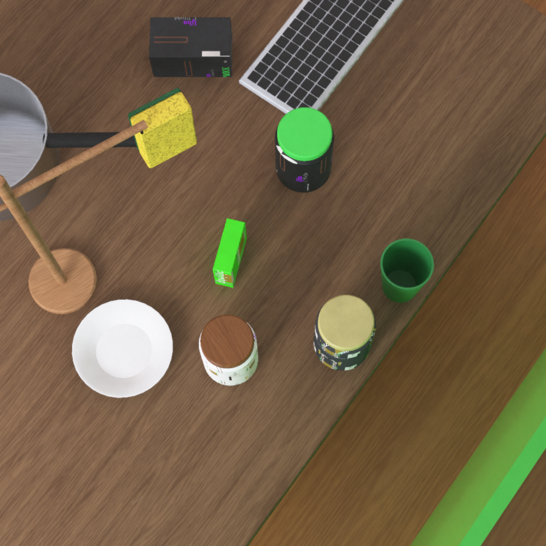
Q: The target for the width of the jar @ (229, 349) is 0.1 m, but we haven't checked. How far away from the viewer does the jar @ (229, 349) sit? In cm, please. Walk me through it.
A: True size ~ 7.8 cm
Endpoints: (201, 357), (256, 342)
Apparent size = sqrt((256 - 201)**2 + (357 - 342)**2) = 57 px
Focal length ~ 1160 px
Depth = focal length * true size / apparent size = 1160 * 7.8 / 57 = 158.7 cm
